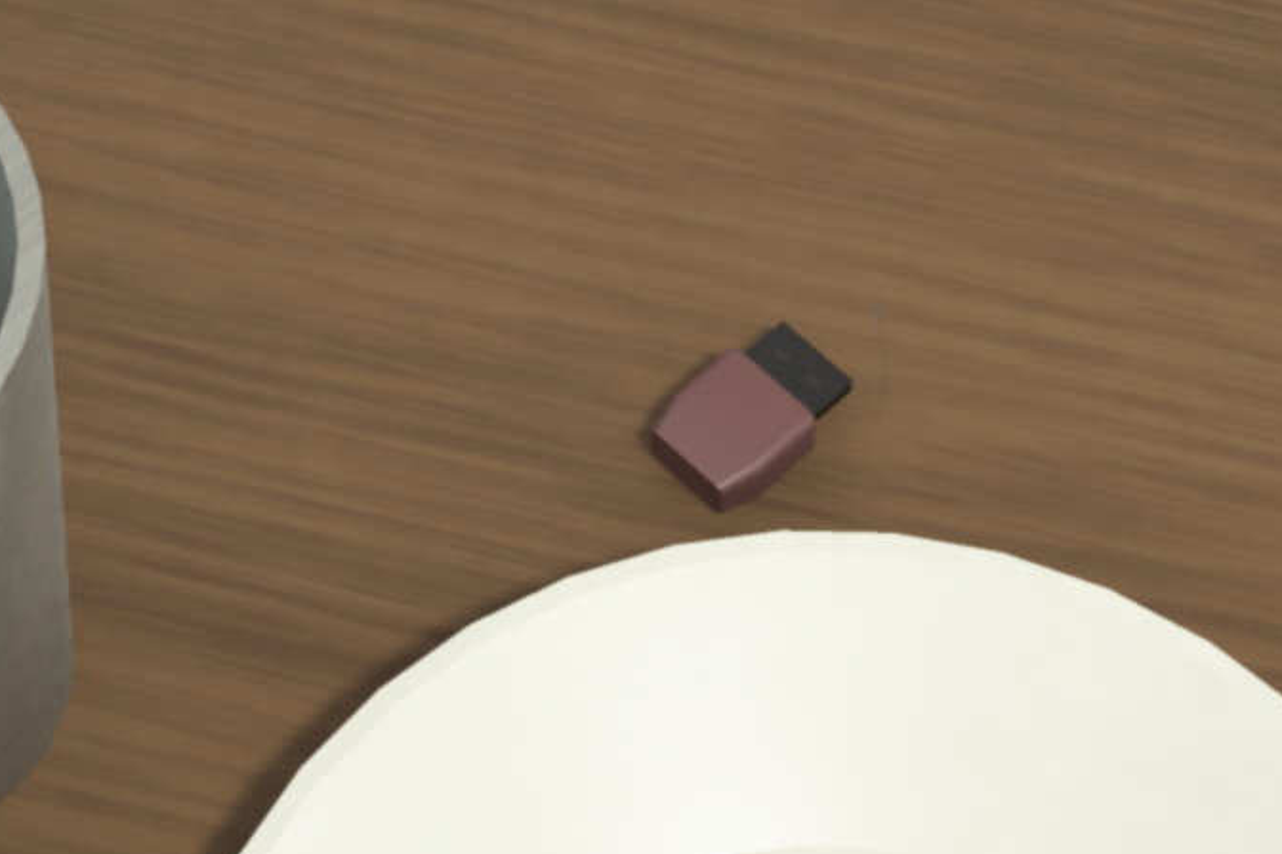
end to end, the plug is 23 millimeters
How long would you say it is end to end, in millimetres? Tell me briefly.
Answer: It's 23 millimeters long.
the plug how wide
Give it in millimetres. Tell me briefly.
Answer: 15 millimeters
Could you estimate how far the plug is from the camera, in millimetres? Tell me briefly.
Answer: That's 398 millimeters.
